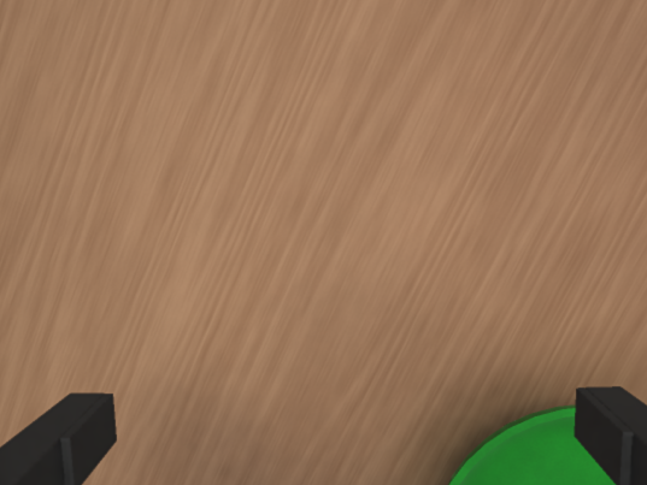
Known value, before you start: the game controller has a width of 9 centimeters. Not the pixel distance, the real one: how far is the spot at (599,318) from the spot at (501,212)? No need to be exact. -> About 6 centimeters.
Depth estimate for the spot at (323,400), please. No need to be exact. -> 22 centimeters from the camera.
